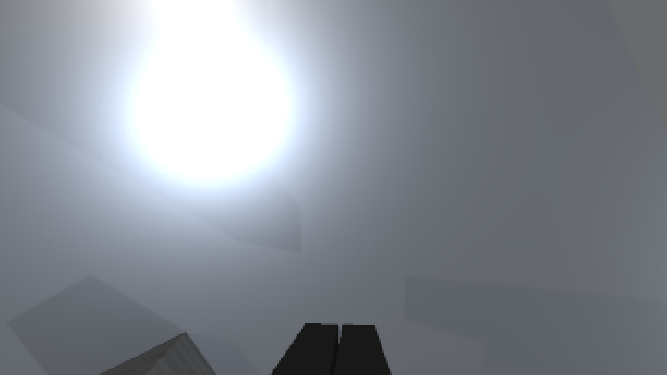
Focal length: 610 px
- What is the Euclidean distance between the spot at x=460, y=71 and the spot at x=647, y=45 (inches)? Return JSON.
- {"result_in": 1.7}
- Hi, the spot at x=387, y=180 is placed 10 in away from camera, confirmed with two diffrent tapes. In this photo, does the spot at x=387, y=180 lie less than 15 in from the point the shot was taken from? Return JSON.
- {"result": true}
